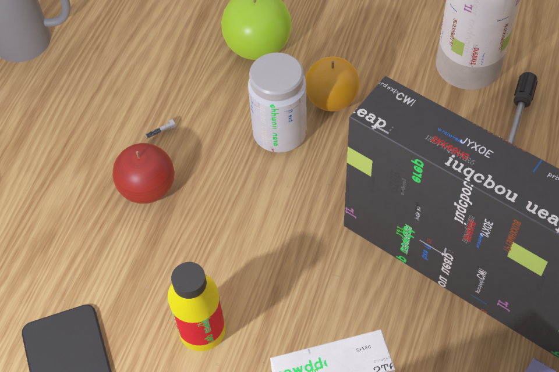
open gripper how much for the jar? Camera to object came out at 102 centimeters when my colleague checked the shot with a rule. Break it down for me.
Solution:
Distance from the camera = 102.0 cm (given)
Opposite edges: (250, 102), (306, 101)
Span in the image = √((306 - 250)² + (102 - 101)²) = 56 px
Focal length ≈ 900 px
True span = distance from the camera · span in the image / focal length = 102.0 · 56 / 900 = 6.3 cm
